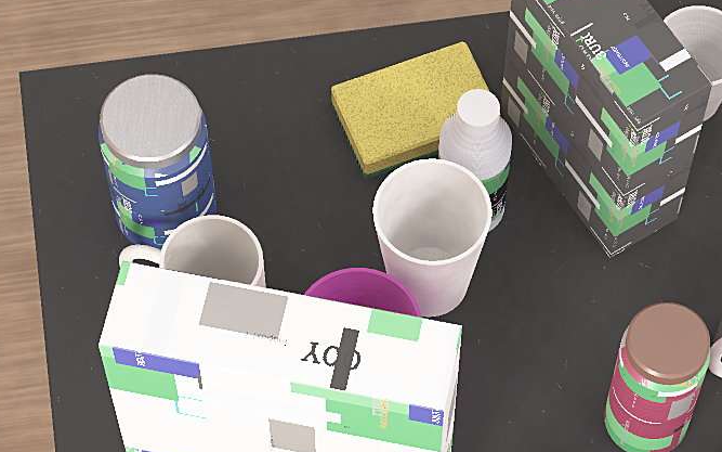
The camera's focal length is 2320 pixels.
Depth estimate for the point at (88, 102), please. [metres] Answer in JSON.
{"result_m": 1.8}
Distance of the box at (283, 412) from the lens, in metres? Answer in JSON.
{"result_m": 1.4}
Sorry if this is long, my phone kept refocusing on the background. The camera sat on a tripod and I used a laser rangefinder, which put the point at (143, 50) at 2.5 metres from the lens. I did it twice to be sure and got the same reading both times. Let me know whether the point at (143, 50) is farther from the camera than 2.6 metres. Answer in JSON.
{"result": false}
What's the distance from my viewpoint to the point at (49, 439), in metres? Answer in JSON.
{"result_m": 2.3}
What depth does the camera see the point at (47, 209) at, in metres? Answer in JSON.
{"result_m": 1.7}
